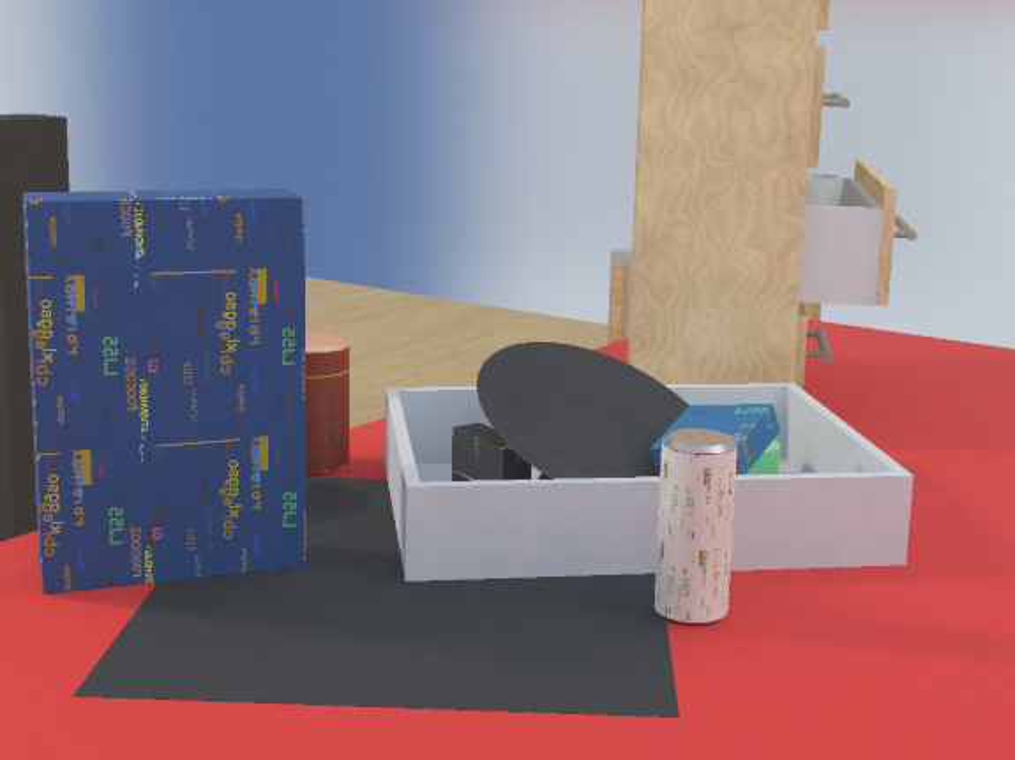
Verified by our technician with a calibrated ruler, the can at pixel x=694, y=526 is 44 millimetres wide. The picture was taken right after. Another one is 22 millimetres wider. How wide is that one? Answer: It works out to 66 millimetres.
